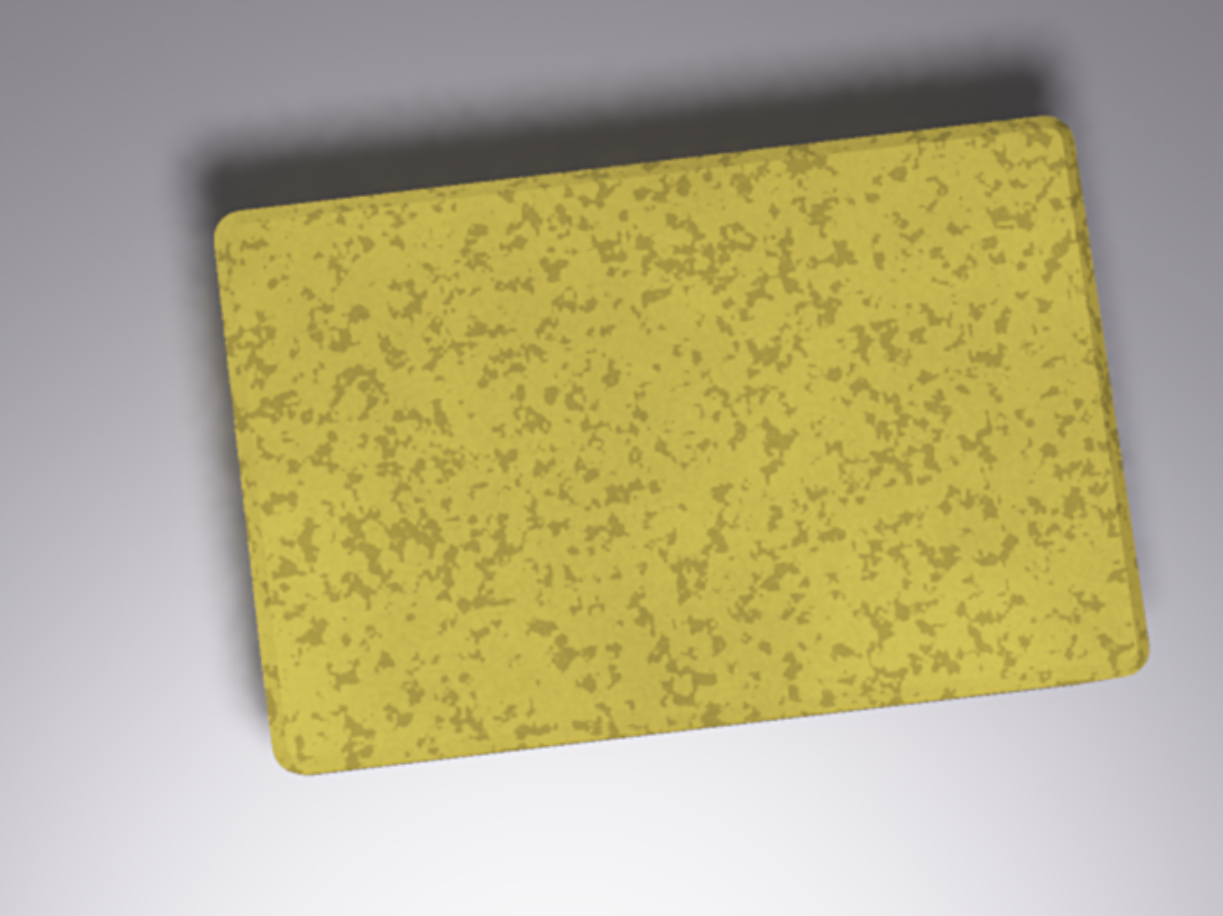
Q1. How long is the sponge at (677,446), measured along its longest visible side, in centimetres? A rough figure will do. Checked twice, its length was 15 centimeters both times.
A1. 15

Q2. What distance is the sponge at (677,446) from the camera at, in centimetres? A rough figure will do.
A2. 58

